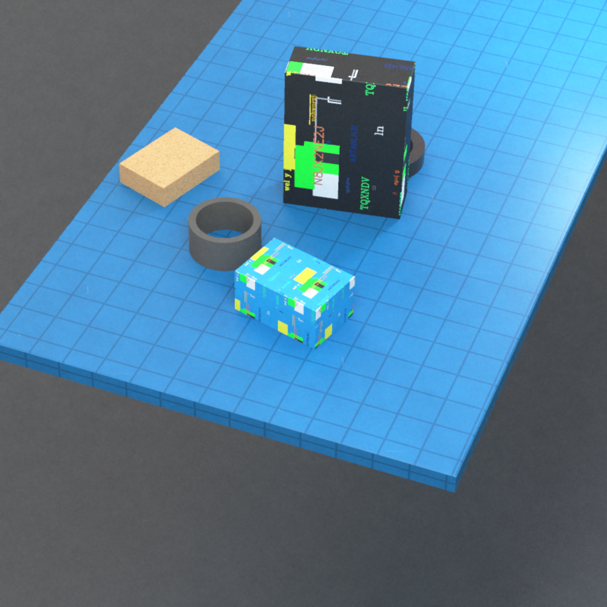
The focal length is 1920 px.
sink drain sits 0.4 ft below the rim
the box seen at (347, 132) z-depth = 8.3 ft
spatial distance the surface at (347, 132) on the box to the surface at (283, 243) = 0.6 ft
